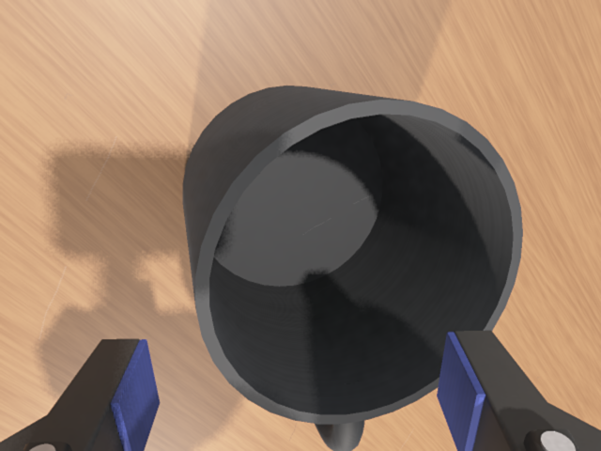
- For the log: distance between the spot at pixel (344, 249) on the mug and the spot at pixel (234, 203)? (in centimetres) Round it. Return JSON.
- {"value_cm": 11}
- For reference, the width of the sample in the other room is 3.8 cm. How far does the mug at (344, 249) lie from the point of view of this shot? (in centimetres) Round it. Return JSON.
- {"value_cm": 19}
